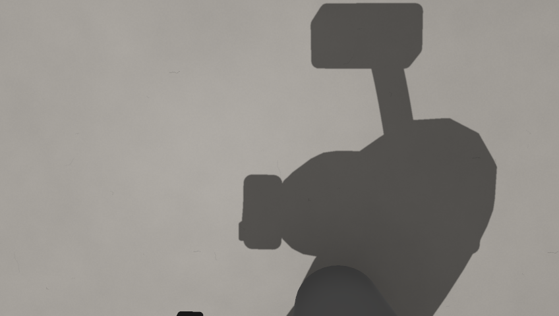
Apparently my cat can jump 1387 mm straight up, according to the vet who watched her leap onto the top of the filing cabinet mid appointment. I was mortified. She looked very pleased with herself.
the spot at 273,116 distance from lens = 194 mm
